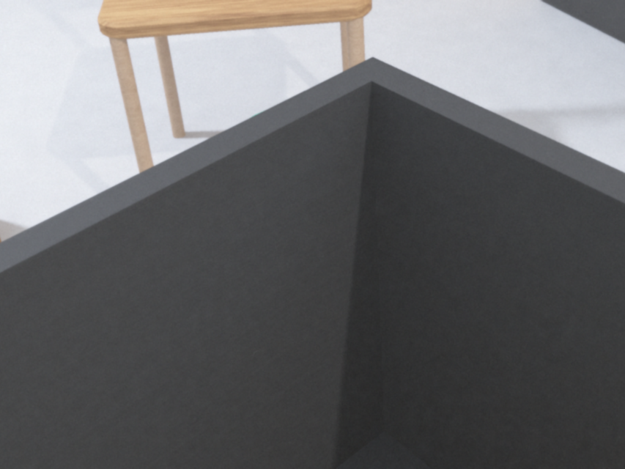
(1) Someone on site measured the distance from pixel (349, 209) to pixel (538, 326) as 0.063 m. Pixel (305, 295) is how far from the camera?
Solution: 0.276 m.
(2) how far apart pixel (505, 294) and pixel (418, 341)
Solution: 0.052 m.
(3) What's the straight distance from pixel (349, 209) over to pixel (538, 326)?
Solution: 0.063 m.
